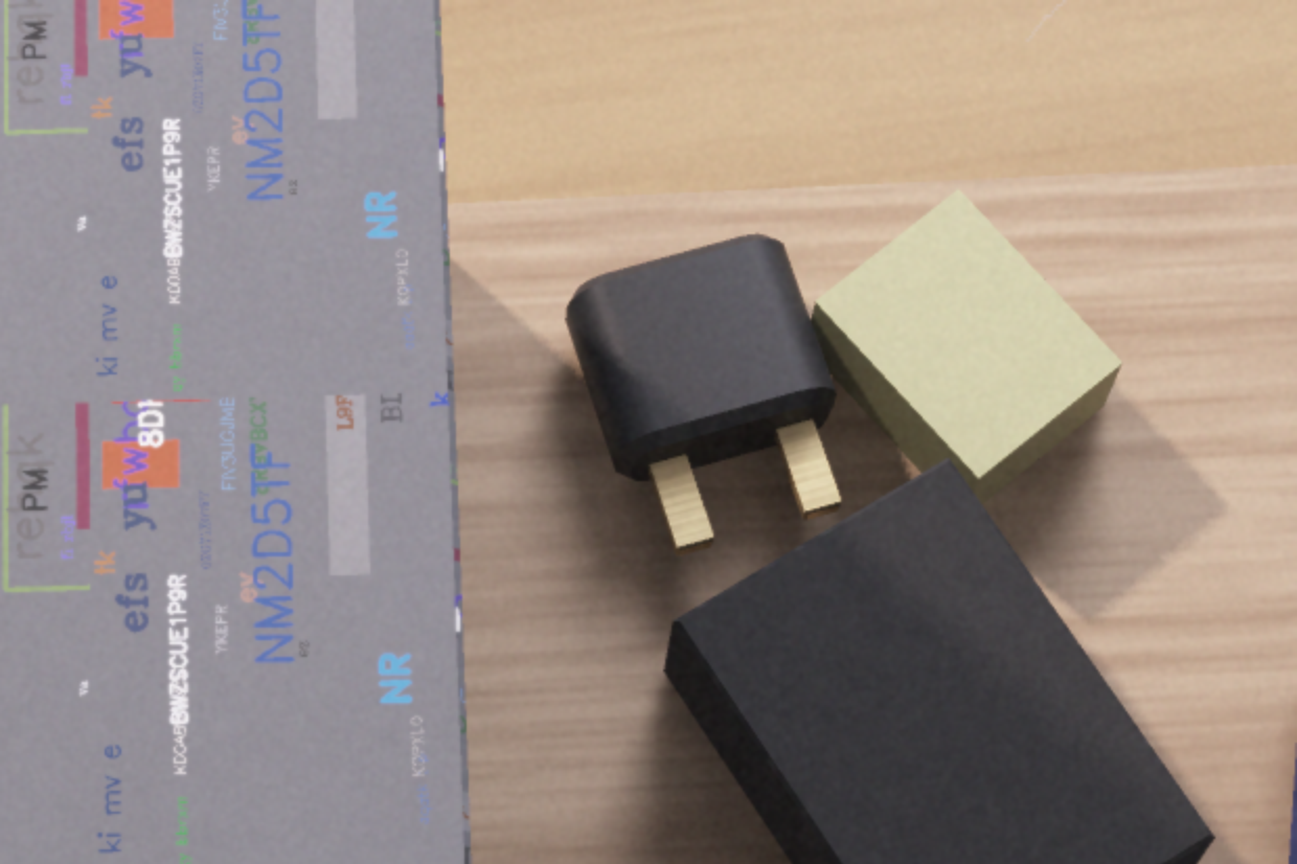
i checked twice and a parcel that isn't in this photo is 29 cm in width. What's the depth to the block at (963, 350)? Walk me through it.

Real size: about 4.3 cm
Opposite edges: (873, 256), (1050, 448)
Apparent size = sqrt((1050 - 873)^2 + (448 - 256)^2) = 261 px
Focal length: about 4290 px
Depth = focal length * real size / apparent size = 4290 * 4.3 / 261 = 70.7 cm
